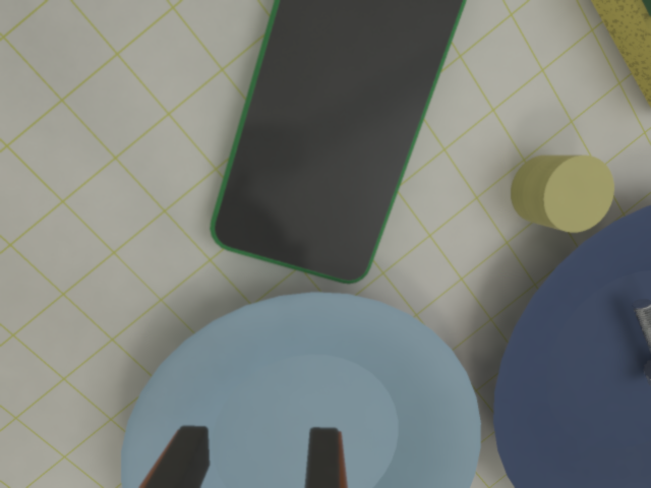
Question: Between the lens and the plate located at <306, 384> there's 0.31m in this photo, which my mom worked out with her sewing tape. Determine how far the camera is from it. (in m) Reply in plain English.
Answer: It's 0.31m away.

